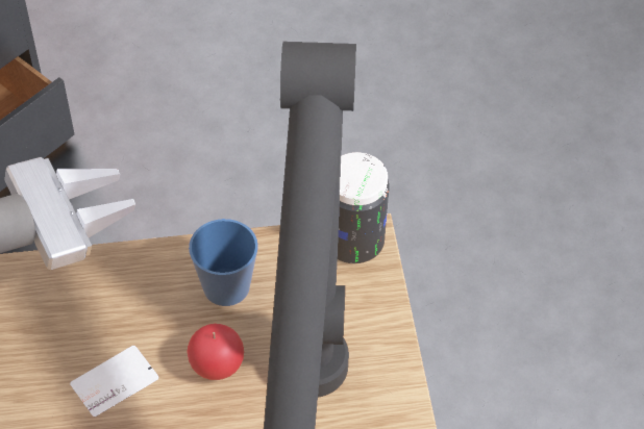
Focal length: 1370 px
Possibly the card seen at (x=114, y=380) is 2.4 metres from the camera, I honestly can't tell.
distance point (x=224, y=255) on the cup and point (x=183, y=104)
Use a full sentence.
Measured point to point, point (x=224, y=255) on the cup and point (x=183, y=104) are 1.04 metres apart.
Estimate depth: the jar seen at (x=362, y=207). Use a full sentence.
The jar seen at (x=362, y=207) sits 1.54 metres from the camera.
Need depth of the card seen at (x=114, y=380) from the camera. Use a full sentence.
The card seen at (x=114, y=380) sits 1.53 metres from the camera.
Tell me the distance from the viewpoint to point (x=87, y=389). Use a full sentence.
Point (x=87, y=389) is at a depth of 1.52 metres.
